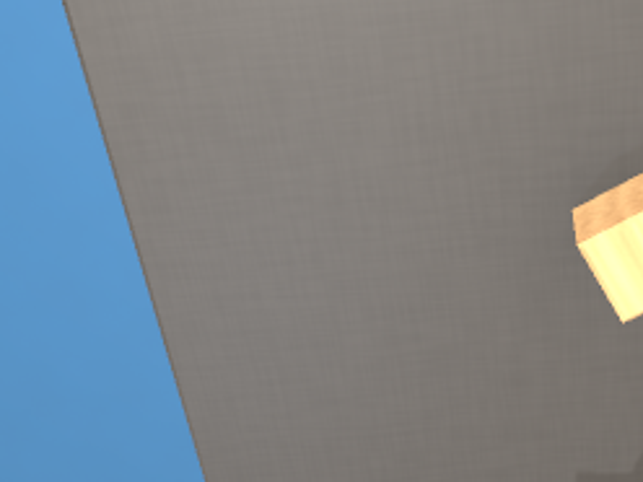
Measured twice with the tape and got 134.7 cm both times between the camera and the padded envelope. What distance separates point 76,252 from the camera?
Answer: 110.6 cm.
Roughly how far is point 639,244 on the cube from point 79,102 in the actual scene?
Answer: 86.8 cm.
